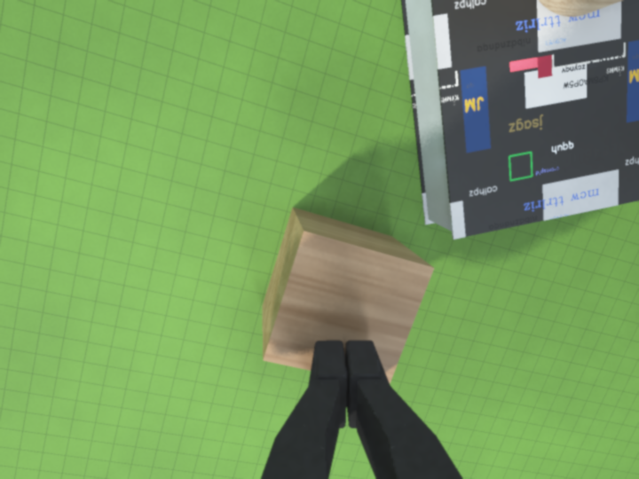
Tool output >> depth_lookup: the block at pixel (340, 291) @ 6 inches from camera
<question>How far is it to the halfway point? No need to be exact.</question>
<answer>3 inches</answer>
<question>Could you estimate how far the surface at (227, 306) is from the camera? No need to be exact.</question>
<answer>8 inches</answer>
